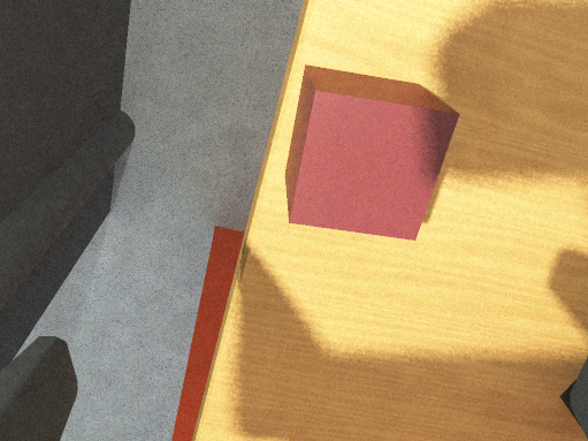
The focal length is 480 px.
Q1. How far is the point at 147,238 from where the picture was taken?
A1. approx. 115 cm

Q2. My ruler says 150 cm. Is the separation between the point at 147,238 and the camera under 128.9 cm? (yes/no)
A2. no

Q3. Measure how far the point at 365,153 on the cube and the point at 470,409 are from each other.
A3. approx. 26 cm

